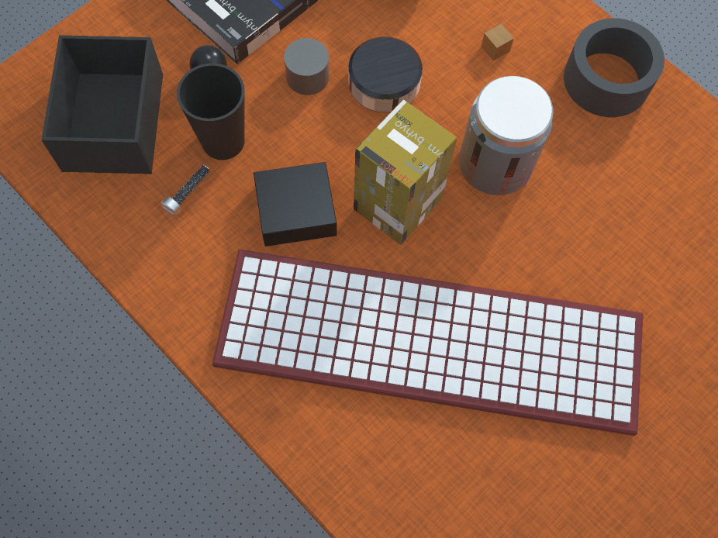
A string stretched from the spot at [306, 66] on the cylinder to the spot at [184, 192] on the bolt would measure 20.1 centimetres.
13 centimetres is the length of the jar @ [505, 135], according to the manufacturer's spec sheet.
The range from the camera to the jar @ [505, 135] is 83.2 centimetres.
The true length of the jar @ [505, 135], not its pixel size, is 13 centimetres.
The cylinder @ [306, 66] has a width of 4.9 centimetres.
